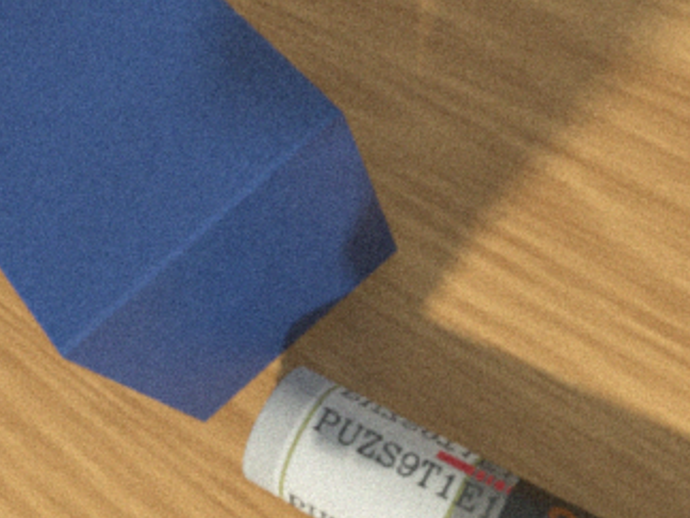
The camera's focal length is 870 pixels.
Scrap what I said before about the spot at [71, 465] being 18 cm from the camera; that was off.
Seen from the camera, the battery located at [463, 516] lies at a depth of 12.8 cm.
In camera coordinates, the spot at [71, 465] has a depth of 16.4 cm.
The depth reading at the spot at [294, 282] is 14.3 cm.
